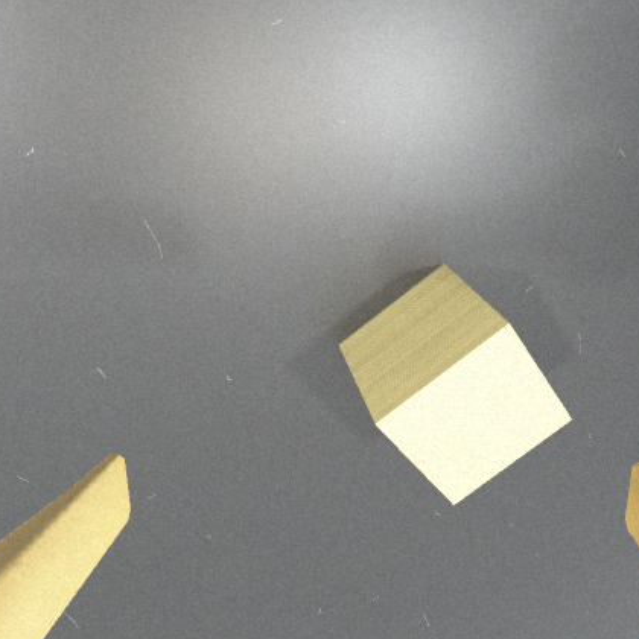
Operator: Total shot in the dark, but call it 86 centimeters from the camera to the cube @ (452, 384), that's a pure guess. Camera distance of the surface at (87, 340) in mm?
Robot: 229
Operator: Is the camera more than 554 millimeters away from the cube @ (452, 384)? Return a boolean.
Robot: False
